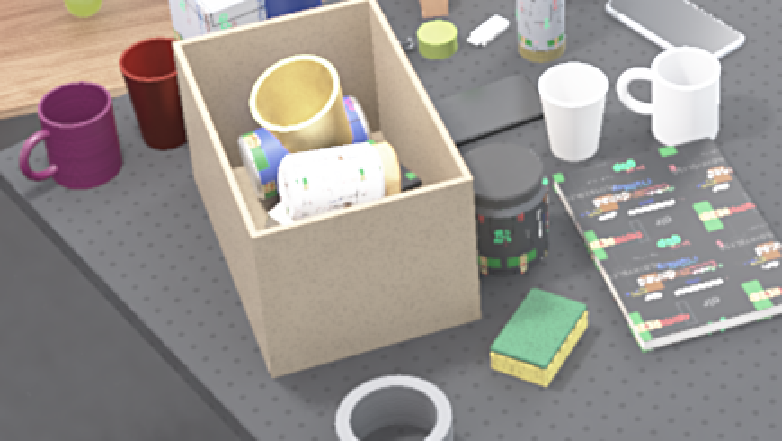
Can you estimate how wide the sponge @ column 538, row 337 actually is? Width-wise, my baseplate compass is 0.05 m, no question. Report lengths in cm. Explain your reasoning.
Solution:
Distance ≈ 195.8 cm
Opposite edges: (512, 318), (567, 355)
Size in the image = √((567 - 512)² + (355 - 318)²) = 66 px
Focal length ≈ 2170 px
Physical size = distance · size in the image / focal length = 195.8 · 66 / 2170 = 6.0 cm
